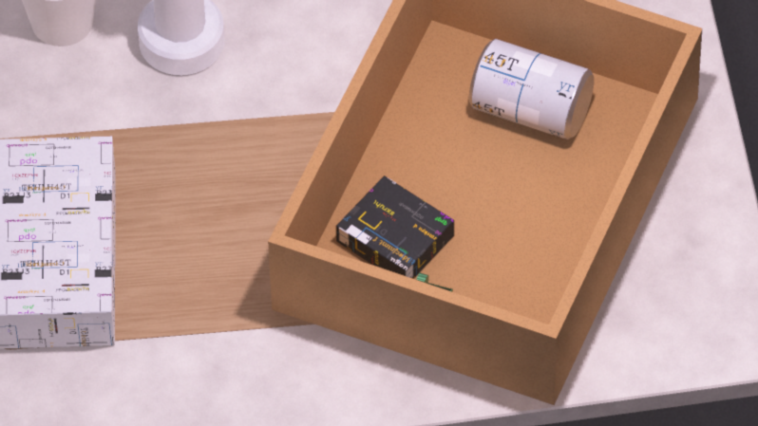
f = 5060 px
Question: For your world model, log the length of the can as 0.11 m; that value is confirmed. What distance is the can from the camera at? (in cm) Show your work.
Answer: Physical span ~ 11.0 cm (given)
Edge pixels: (475, 70), (588, 107)
Span in pixels = sqrt((588 - 475)**2 + (107 - 70)**2) = 119 px
Distance = focal length * physical span / span in pixels = 5060 * 11.0 / 119 = 467.7 cm
